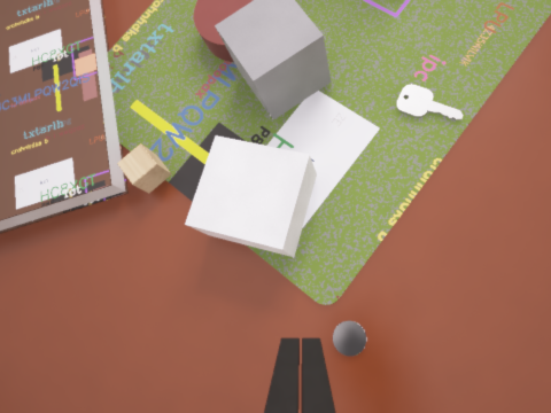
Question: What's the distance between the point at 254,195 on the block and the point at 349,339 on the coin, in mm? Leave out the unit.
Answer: 103

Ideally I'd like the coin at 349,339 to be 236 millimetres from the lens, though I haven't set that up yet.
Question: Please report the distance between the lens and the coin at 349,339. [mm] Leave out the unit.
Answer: 228

